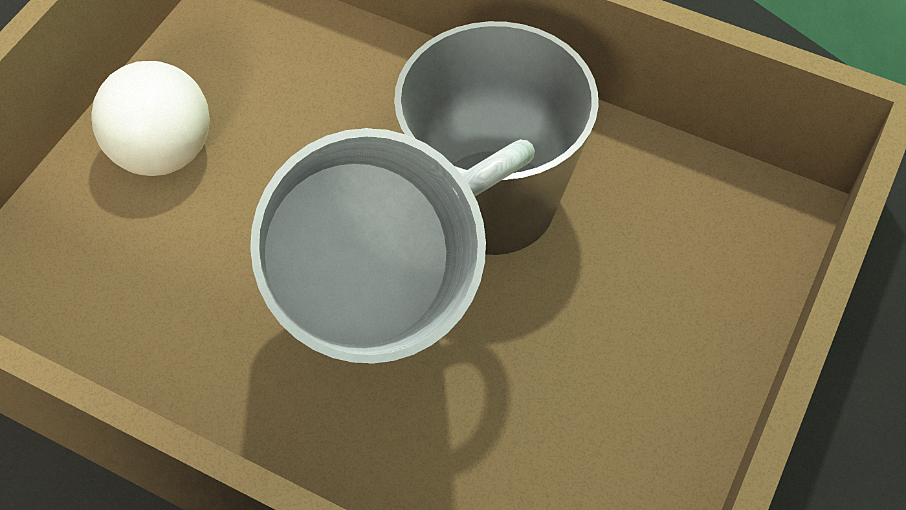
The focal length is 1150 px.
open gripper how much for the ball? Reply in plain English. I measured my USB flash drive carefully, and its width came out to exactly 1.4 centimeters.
About 5.5 centimeters across.
